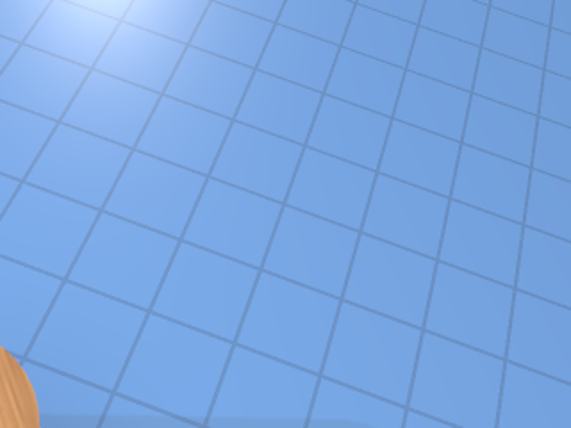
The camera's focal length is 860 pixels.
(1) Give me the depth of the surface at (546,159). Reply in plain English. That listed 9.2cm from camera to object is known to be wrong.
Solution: Looks like 27.7cm.
